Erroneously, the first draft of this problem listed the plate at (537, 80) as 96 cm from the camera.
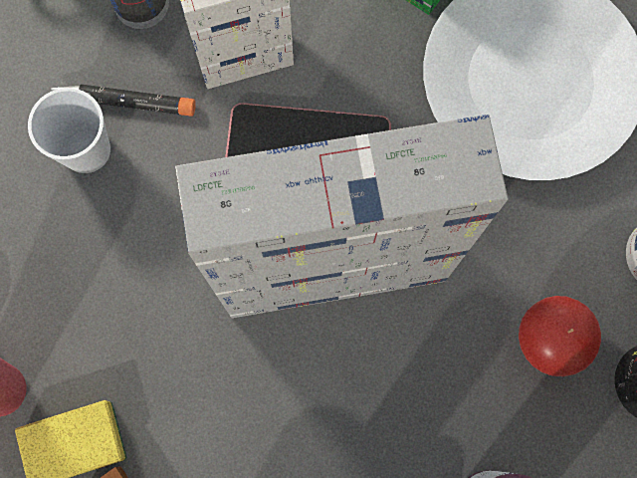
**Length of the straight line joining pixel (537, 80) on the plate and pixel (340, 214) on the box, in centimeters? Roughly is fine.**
42 cm

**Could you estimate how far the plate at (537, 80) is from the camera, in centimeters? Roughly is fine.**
Roughly 94 cm.

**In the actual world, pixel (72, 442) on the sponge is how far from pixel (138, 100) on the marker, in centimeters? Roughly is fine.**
About 33 cm apart.

